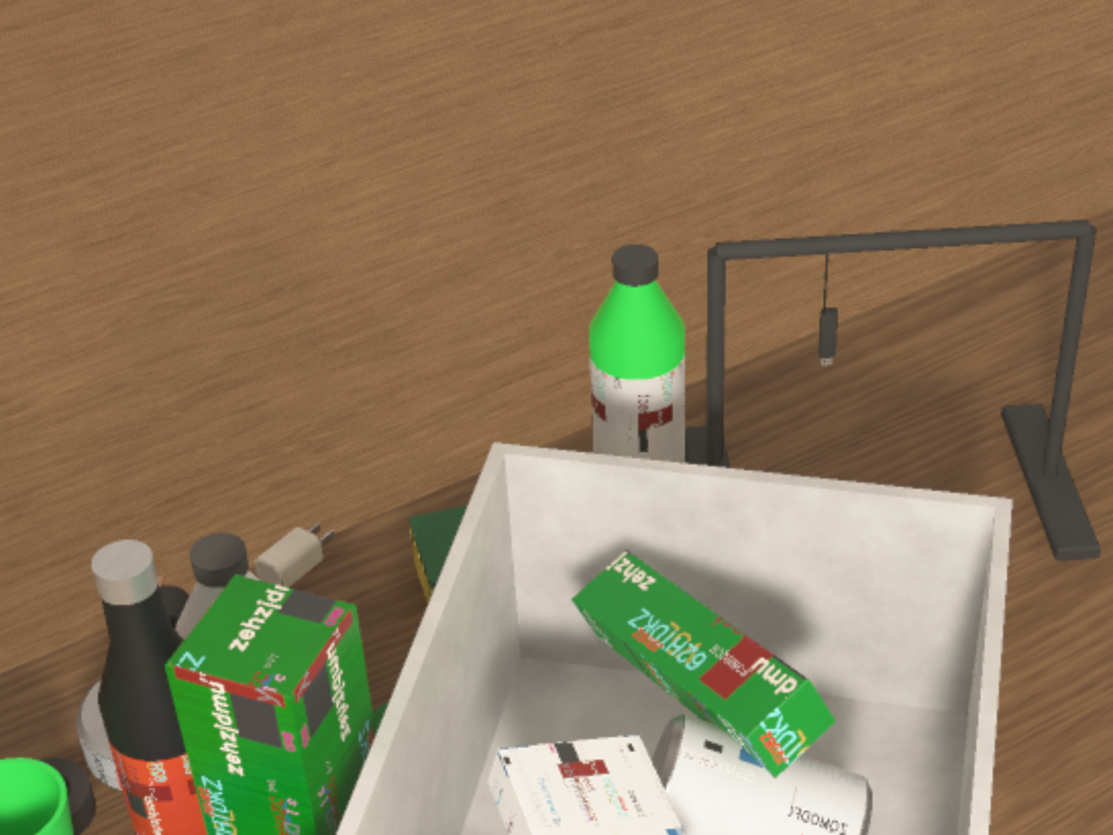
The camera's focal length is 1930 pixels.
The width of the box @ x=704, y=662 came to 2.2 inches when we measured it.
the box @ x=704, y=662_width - 2.2 inches
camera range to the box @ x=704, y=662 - 45.5 inches
